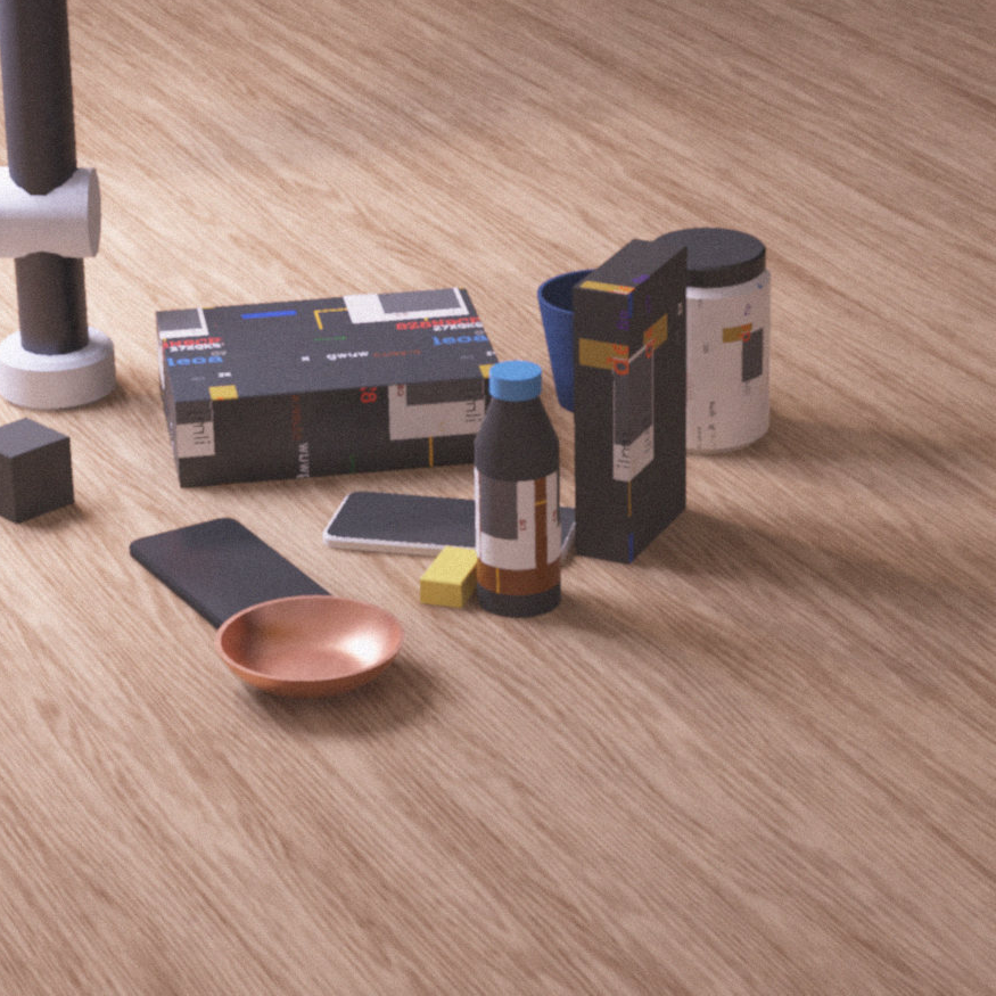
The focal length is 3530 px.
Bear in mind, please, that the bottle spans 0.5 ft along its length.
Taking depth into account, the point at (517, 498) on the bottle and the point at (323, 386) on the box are 0.8 ft apart.
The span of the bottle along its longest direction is 0.5 ft.
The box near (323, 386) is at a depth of 7.4 ft.
